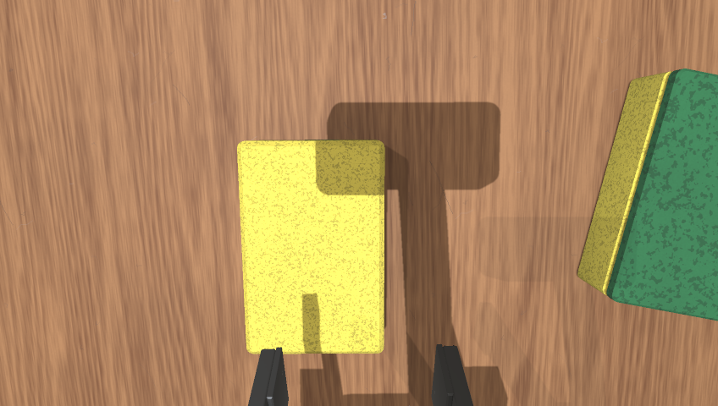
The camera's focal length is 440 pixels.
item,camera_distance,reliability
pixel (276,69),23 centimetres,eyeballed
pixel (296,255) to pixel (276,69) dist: 8 centimetres
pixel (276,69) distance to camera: 19 centimetres
